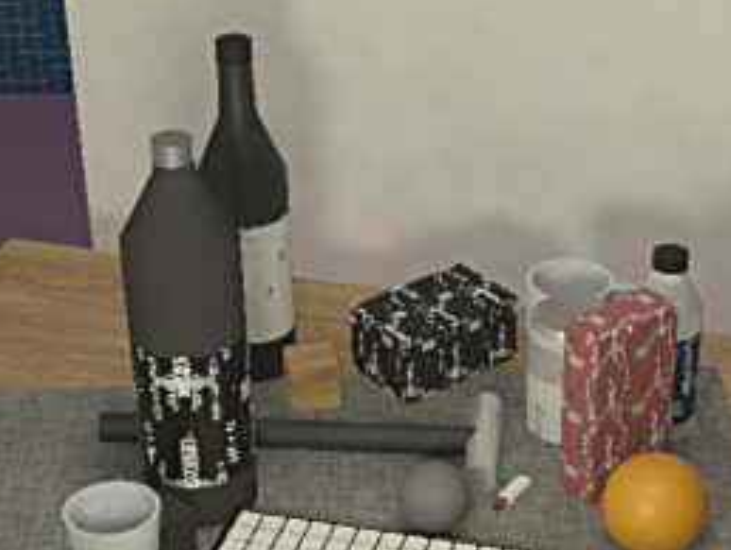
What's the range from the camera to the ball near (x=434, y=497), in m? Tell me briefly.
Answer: Its depth is about 1.46 meters.
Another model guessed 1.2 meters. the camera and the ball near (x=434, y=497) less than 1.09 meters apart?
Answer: no
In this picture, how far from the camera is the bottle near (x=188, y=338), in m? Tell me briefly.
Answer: I'd estimate 1.43 meters.
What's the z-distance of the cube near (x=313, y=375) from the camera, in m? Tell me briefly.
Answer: Roughly 1.64 meters from the viewpoint.
